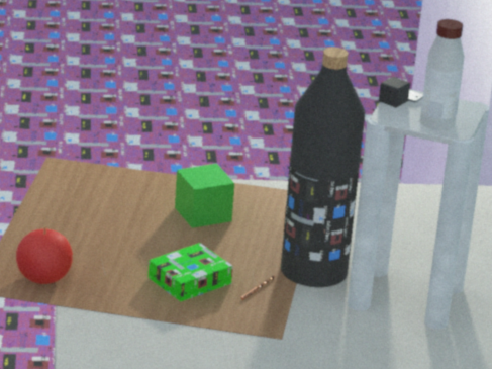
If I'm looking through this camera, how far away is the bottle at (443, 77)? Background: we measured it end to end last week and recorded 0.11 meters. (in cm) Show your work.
True size: about 11.0 cm (as stated)
Edge pixels: (436, 130), (450, 19)
Size in the image = sqrt((450 - 436)^2 + (130 - 19)^2) = 112 px
Focal length: about 1870 px
Depth = focal length * true size / size in the image = 1870 * 11.0 / 112 = 183.7 cm
